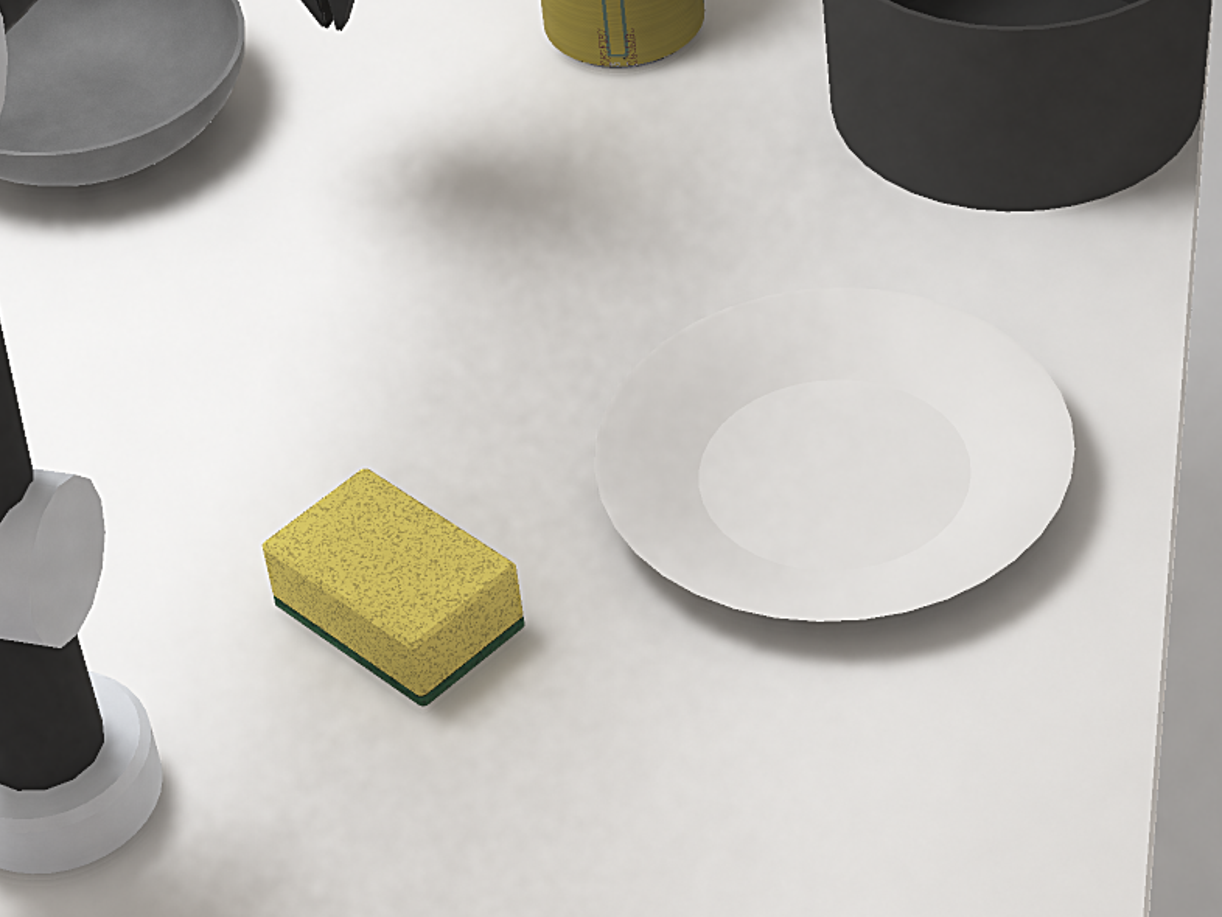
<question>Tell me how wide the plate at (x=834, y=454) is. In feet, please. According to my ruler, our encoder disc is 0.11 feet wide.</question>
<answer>about 0.7 feet</answer>
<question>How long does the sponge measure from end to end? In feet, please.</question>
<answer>about 0.4 feet</answer>
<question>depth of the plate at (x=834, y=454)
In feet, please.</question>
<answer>about 4.9 feet</answer>
